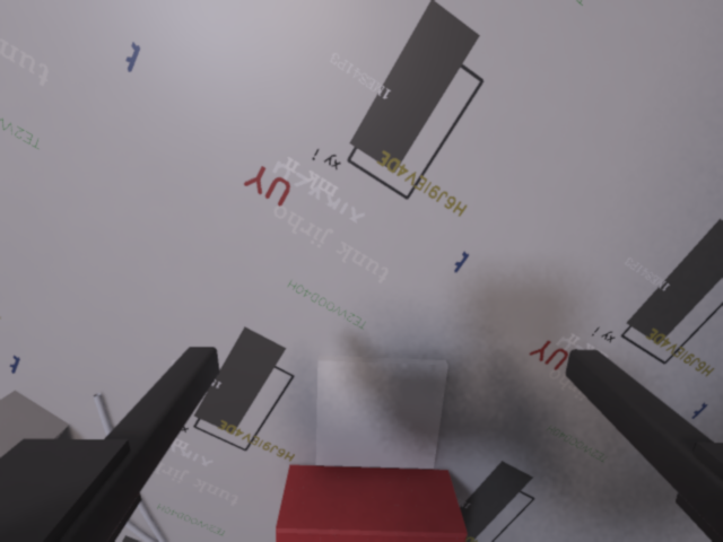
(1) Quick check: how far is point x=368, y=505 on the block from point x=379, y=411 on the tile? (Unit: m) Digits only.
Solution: 0.051
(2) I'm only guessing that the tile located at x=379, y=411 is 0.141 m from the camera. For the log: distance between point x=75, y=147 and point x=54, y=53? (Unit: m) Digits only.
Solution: 0.04
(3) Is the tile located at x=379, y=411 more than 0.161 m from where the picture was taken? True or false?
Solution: True.
